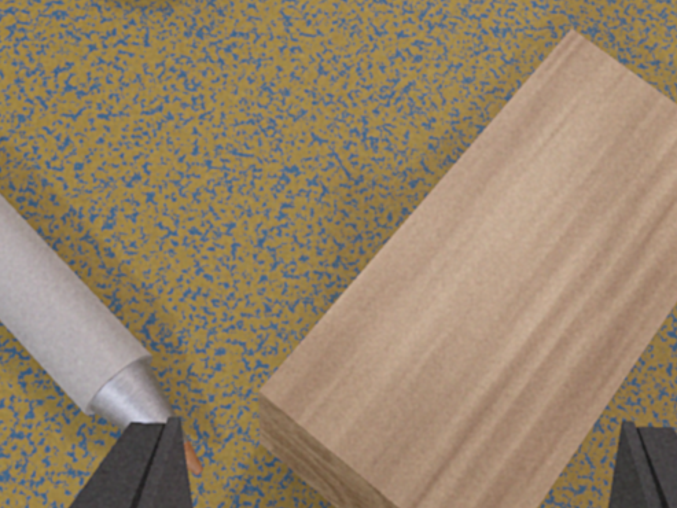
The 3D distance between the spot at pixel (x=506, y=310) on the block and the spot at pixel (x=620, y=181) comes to 3 cm.
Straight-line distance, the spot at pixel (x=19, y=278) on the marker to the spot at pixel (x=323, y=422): 8 cm.
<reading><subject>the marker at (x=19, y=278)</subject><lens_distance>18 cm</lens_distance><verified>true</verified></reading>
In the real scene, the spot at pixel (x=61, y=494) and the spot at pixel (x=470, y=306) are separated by 9 cm, point to point.
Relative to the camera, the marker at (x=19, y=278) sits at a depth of 18 cm.
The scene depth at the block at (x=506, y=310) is 15 cm.
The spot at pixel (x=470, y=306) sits 15 cm from the camera.
